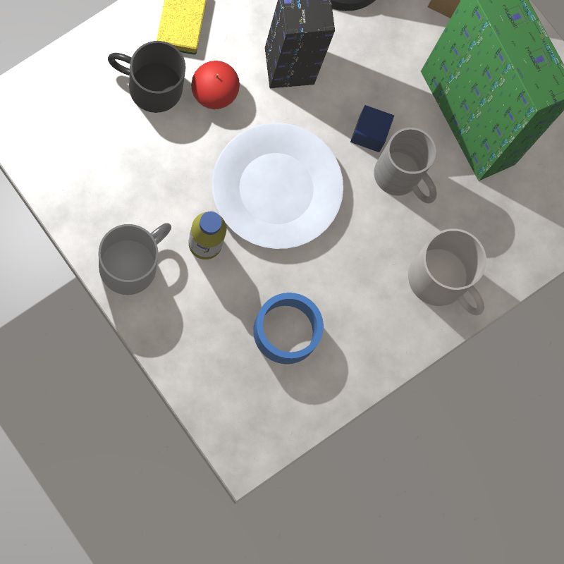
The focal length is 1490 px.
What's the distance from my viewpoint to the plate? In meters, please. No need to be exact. About 2.2 metres from the camera.
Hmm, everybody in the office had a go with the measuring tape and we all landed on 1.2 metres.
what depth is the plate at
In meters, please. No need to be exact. 1.2 metres, as you mentioned.
